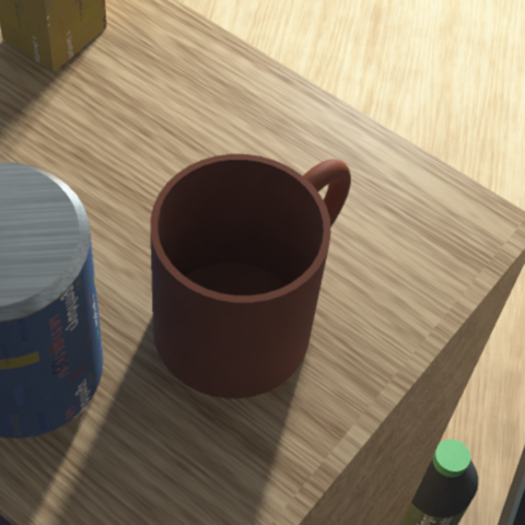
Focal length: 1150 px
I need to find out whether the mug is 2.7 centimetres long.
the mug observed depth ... 54.6 centimetres
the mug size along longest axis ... 11 centimetres
